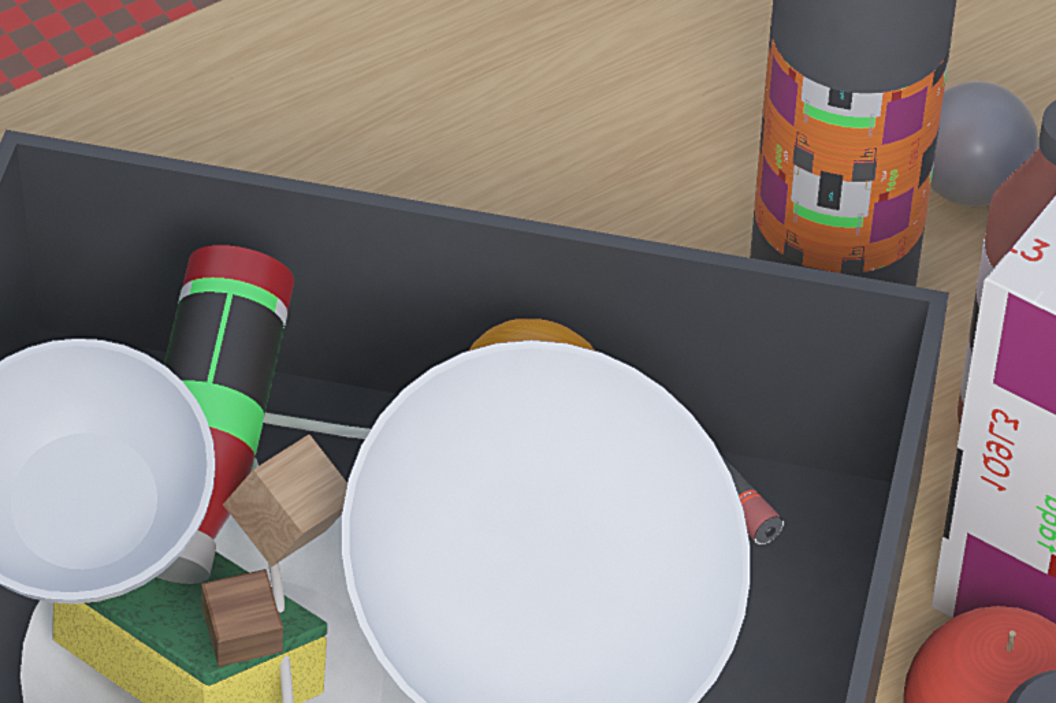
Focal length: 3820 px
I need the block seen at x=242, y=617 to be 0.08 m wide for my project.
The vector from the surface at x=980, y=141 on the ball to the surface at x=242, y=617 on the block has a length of 0.44 m.
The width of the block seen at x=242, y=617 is 0.03 m.
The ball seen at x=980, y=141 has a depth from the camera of 1.71 m.
